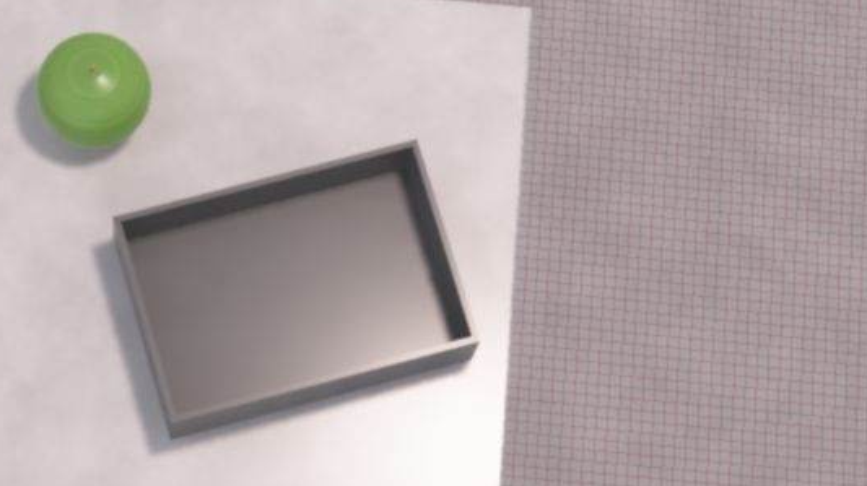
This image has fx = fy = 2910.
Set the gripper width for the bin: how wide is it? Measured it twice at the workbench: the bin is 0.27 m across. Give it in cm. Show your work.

Physical size = 27.0 cm (as stated)
So the width is 27.0 cm.
